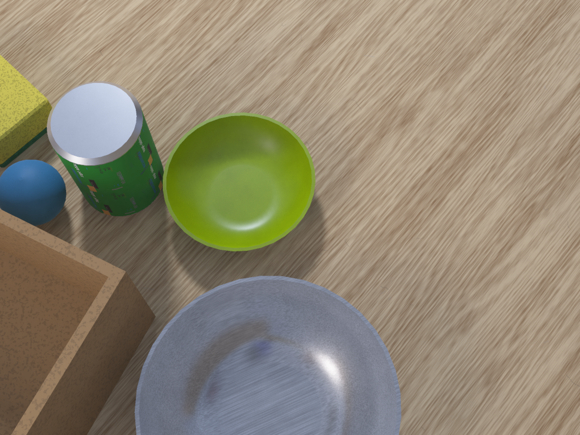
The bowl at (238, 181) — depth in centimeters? about 69.7 cm
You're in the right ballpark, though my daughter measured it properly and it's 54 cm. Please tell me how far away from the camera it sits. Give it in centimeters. 54 cm
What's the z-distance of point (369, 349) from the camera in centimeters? about 46.4 cm
